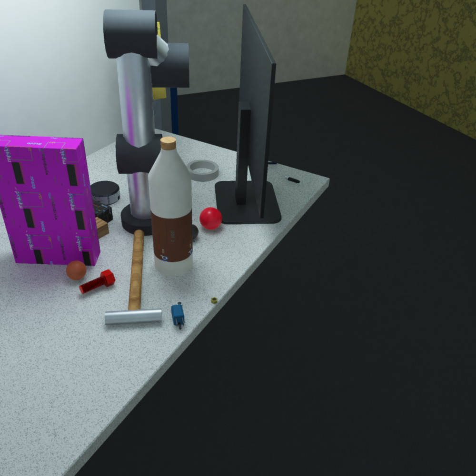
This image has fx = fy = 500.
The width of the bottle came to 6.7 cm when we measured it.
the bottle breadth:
6.7 cm
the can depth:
105.8 cm
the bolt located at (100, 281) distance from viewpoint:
84.1 cm
